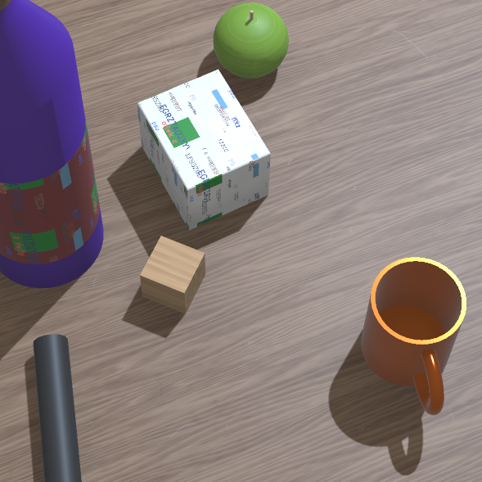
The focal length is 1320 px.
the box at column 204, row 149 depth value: 38.5 inches
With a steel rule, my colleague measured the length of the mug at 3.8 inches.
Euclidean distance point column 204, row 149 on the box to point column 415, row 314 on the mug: 7.8 inches
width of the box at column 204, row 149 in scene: 3.4 inches
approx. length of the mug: 3.8 inches
